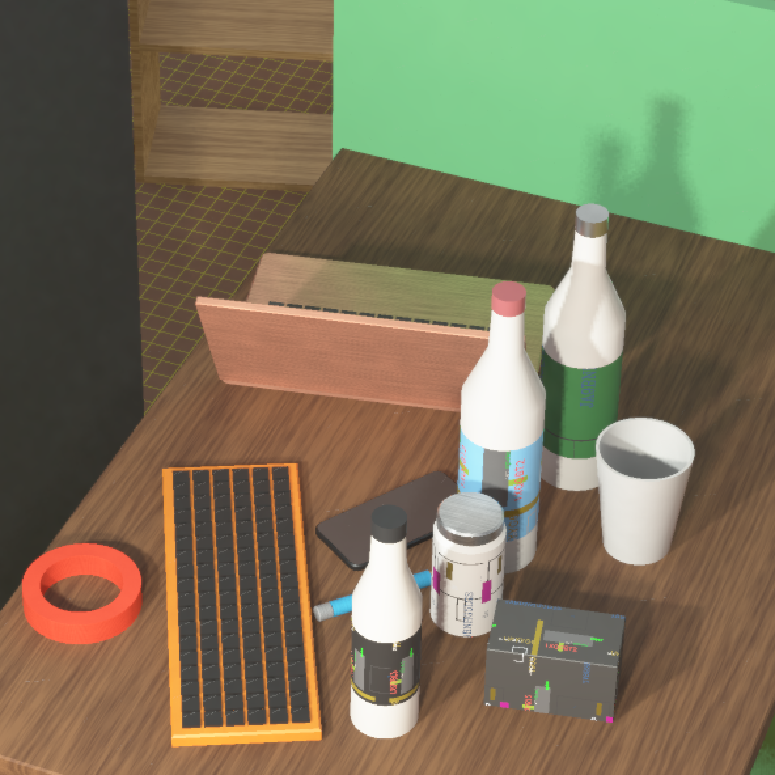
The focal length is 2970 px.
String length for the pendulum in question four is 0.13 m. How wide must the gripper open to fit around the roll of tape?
Approx. 0.11 m.
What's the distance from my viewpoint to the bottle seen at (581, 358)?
Approx. 2.76 m.
